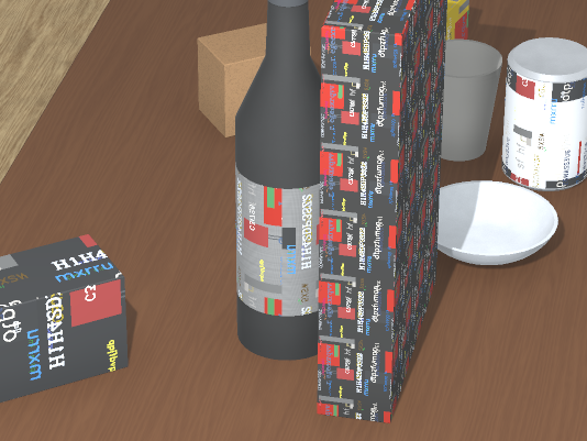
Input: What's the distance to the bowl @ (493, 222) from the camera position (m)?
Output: 2.06
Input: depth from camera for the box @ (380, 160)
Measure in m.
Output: 1.71
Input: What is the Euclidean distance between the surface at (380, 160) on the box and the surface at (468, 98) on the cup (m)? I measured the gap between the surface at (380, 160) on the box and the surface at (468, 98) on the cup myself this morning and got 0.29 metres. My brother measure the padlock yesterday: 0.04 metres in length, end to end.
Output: 0.29
